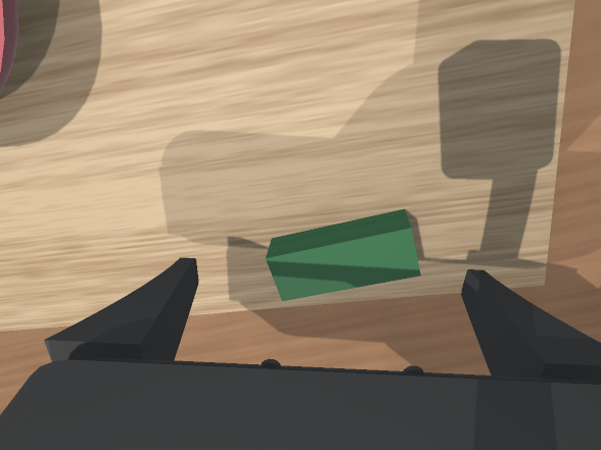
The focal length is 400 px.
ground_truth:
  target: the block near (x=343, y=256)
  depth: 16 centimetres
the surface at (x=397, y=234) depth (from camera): 15 centimetres
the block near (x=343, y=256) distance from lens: 16 centimetres
